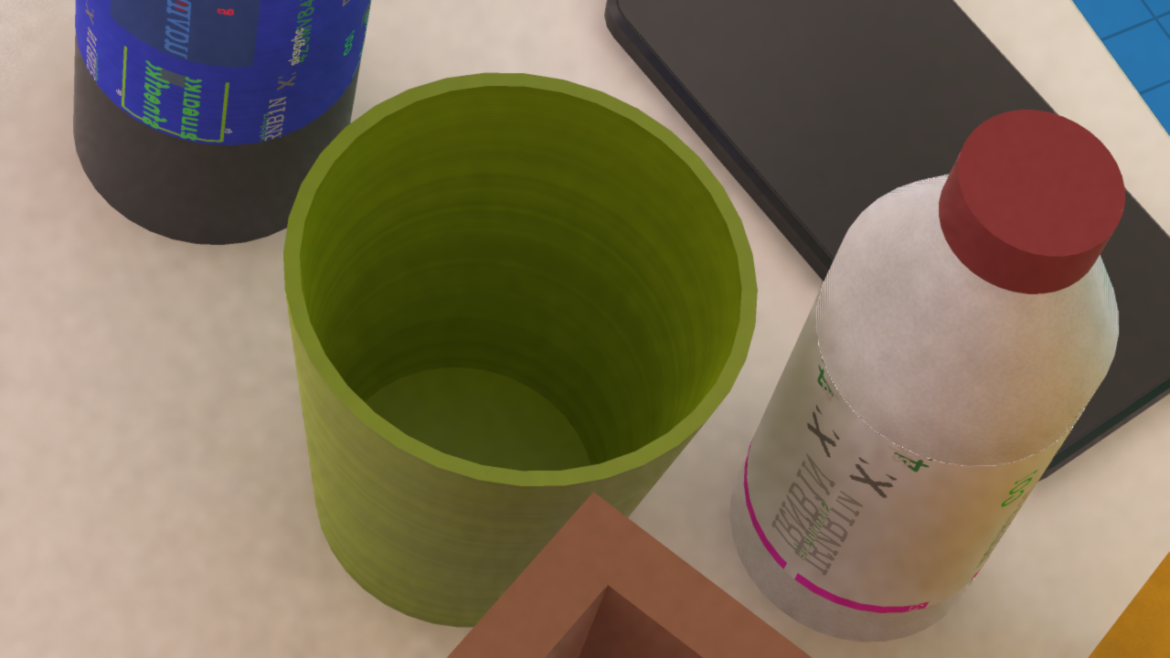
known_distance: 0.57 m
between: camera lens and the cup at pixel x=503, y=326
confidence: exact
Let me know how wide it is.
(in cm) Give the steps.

Distance ~ 57.0 cm (from the question)
Edge pixels: (308, 448), (706, 166)
Apparent span = sqrt((706 - 308)**2 + (448 - 166)**2) = 488 px
Focal length ~ 3020 px
Real span = distance * apparent span / focal length = 57.0 * 488 / 3020 = 9.2 cm
